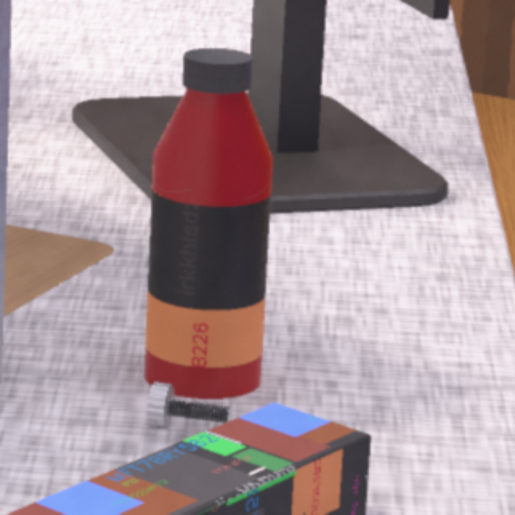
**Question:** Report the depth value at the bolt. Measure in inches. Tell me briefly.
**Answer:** The range from the camera to the bolt is 43.5 in.

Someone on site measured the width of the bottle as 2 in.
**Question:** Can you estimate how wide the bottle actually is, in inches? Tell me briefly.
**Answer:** The true width of the bottle is 2 in.

